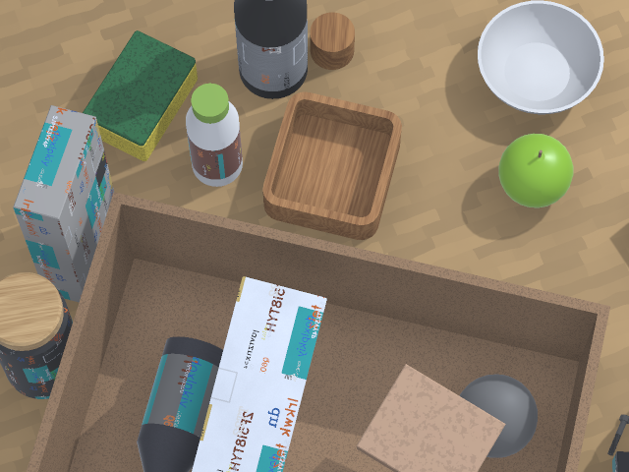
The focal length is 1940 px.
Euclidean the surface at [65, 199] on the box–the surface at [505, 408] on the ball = 0.38 meters
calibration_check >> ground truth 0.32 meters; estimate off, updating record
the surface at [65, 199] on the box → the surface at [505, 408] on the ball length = 0.32 meters
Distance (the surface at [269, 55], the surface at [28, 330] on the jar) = 0.27 meters
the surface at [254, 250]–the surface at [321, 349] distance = 0.1 meters
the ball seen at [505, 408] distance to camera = 1.29 meters
